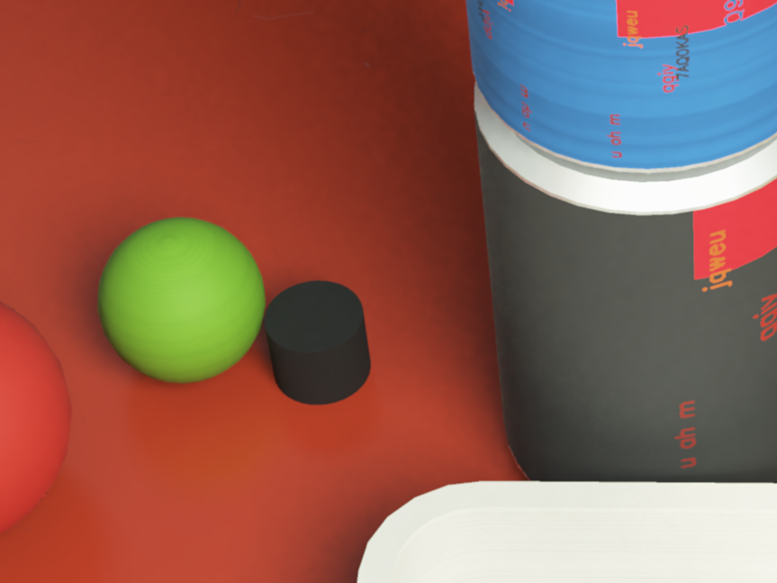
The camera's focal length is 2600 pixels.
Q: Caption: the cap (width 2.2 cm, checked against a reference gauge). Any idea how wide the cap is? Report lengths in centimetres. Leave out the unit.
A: 2.2
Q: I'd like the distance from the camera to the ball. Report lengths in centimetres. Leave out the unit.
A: 57.4
